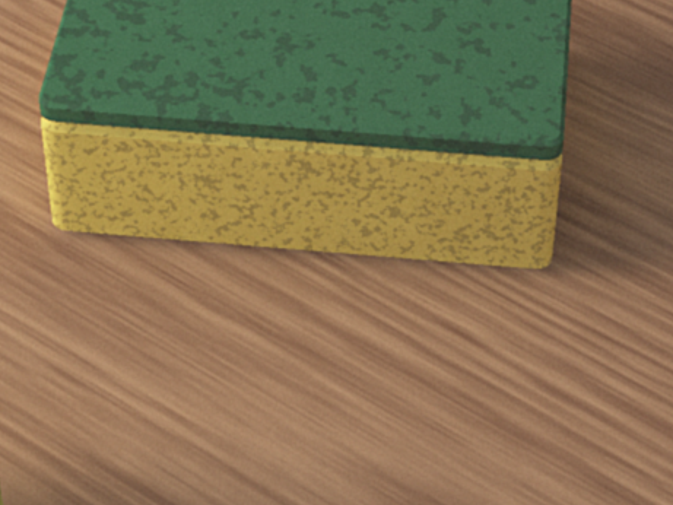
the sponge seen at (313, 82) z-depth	51 centimetres
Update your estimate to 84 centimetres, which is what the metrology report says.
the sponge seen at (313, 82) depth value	84 centimetres
